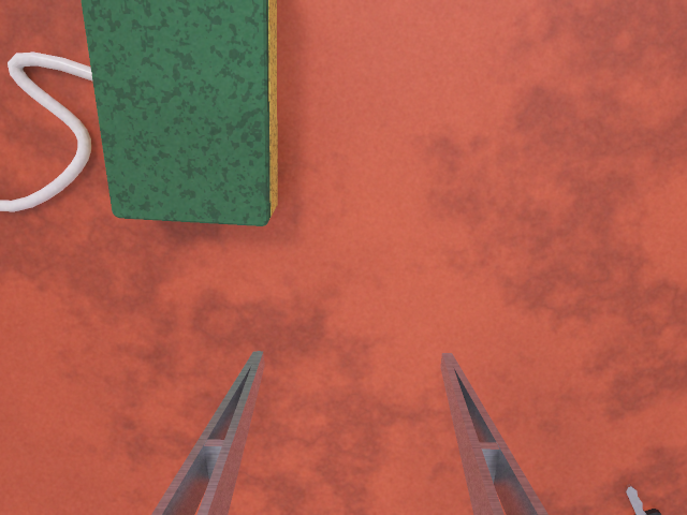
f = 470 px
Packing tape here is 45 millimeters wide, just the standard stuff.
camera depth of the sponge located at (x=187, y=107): 188 millimeters
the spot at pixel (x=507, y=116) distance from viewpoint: 213 millimeters
